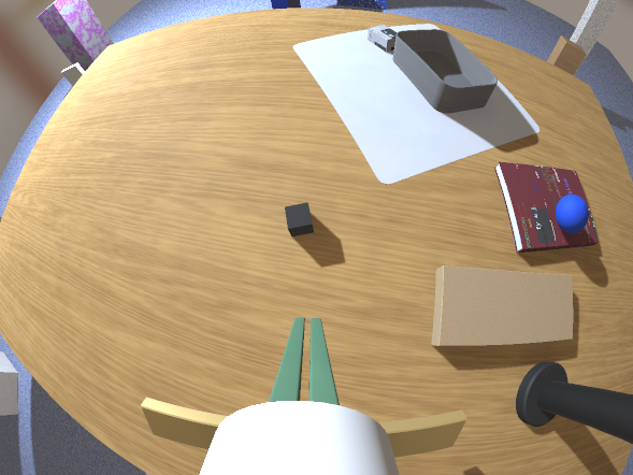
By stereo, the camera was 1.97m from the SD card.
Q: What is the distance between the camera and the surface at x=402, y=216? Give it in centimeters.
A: It's about 33.1 cm away.
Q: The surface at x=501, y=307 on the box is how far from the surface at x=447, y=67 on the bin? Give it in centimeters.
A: About 45.6 cm, straight-line.
